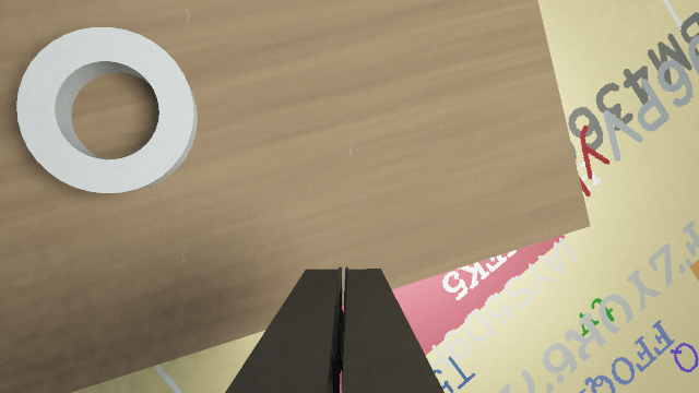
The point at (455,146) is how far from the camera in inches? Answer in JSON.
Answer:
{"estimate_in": 8.9}
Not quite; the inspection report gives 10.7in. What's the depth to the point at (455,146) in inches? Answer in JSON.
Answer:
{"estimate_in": 10.7}
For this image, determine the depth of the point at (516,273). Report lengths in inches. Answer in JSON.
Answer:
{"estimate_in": 11.1}
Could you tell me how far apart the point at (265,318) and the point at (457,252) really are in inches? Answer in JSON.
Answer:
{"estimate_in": 3.8}
